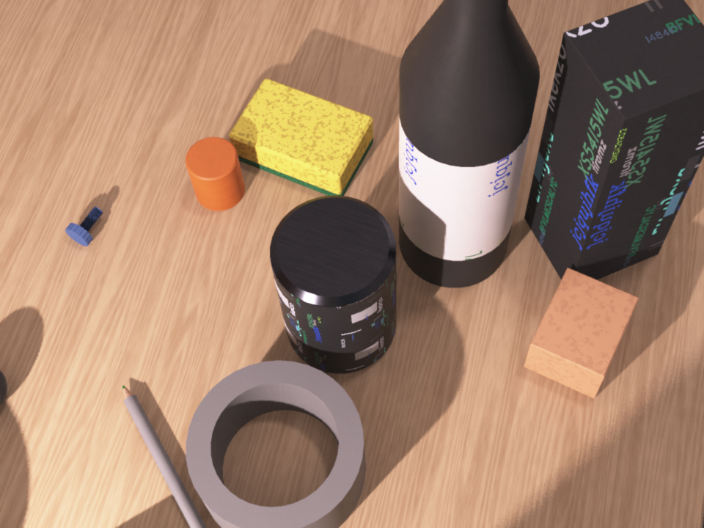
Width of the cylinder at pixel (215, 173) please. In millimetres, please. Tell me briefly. 35mm, roughly.
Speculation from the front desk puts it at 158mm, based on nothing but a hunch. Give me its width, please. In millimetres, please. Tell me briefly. About 35mm.
